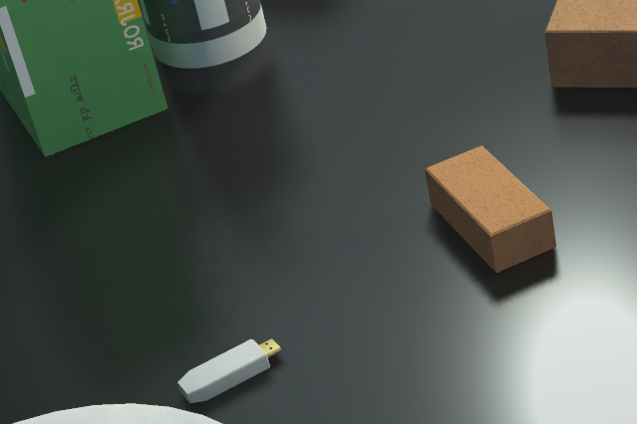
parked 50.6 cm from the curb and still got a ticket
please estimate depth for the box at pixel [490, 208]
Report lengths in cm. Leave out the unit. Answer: 64.2
